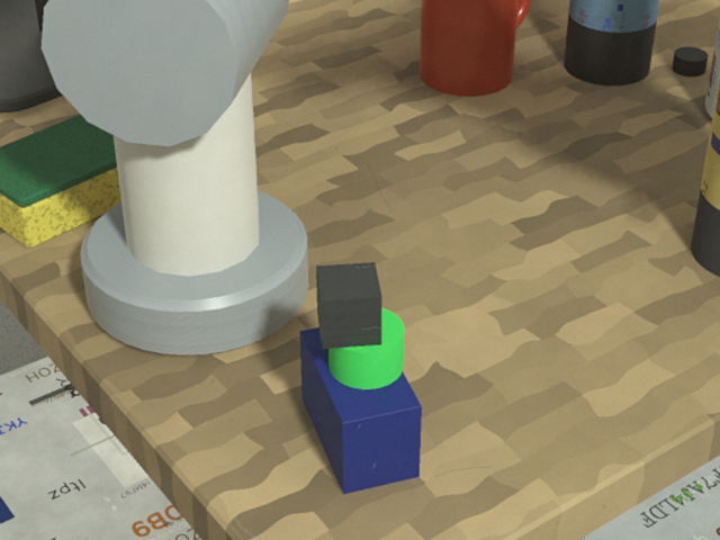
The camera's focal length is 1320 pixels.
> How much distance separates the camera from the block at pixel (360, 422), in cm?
56.1
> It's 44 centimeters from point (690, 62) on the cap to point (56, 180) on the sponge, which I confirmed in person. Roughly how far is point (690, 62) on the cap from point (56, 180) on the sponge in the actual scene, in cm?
44
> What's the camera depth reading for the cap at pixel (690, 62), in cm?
90.3
